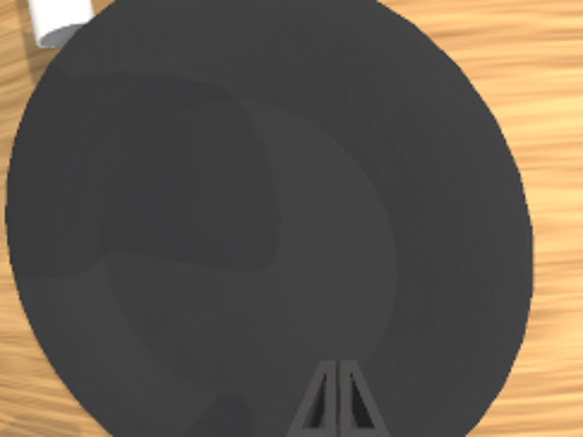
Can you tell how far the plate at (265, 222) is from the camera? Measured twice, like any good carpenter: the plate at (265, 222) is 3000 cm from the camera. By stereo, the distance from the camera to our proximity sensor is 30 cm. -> That 3000 cm doesn't fit this picture. I'd estimate 19.2 cm.
